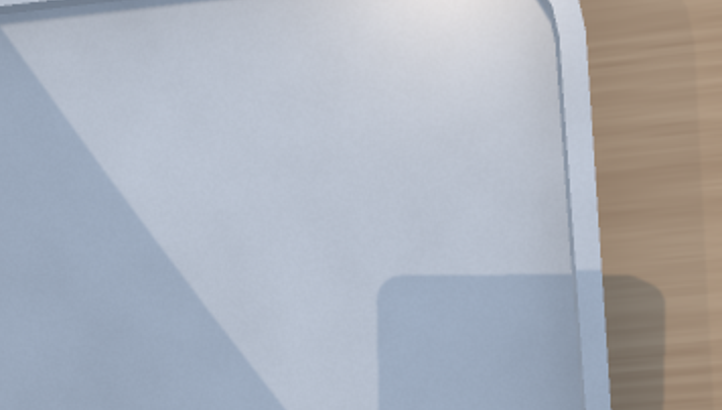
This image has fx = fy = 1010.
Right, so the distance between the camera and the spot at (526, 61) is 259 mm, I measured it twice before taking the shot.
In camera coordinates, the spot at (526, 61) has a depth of 259 mm.
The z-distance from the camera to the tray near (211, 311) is 273 mm.
